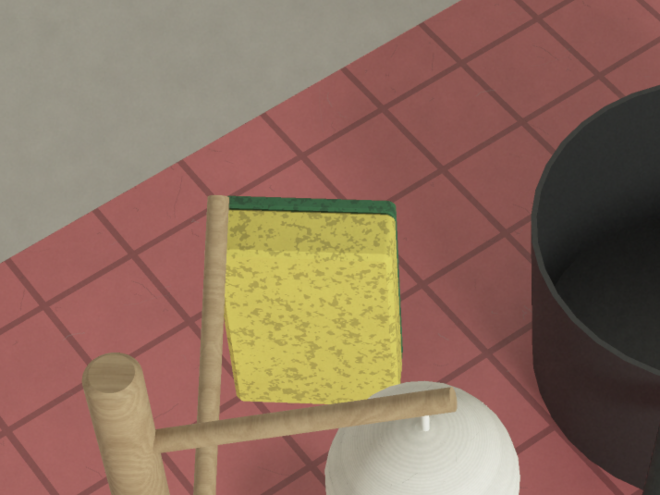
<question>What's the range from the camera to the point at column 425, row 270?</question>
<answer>The point at column 425, row 270 sits about 125 cm away.</answer>
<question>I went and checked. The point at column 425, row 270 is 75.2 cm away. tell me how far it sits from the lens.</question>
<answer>The depth is 75.2 cm.</answer>
